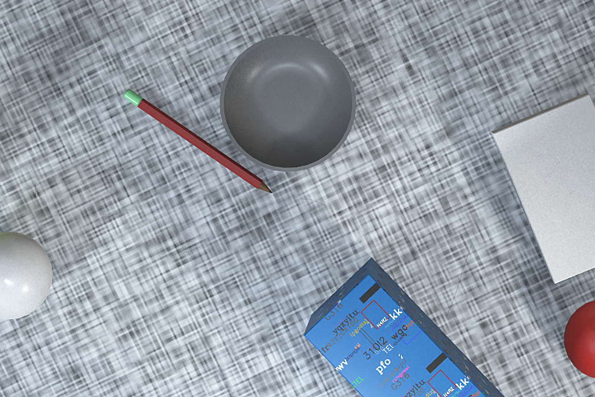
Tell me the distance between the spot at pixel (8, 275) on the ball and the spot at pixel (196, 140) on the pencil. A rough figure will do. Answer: It comes to 0.2 metres.
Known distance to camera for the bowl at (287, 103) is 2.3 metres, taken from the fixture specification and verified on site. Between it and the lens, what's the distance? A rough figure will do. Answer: You said it's 2.3 metres.
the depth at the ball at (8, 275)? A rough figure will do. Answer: That's 2.3 metres.
